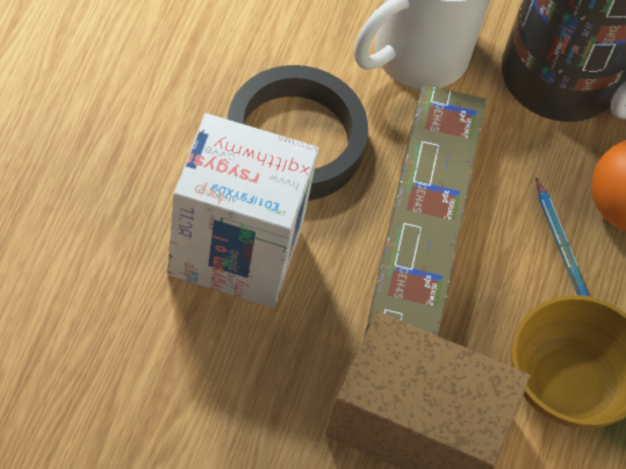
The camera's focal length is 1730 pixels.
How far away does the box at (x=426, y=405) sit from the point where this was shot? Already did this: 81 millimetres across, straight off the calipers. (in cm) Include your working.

Real size = 8.1 cm (your figure)
Opposite edges: (348, 373), (504, 438)
Size in the image = sqrt((504 - 348)^2 + (438 - 373)^2) = 169 px
Distance = focal length * real size / size in the image = 1730 * 8.1 / 169 = 82.9 cm
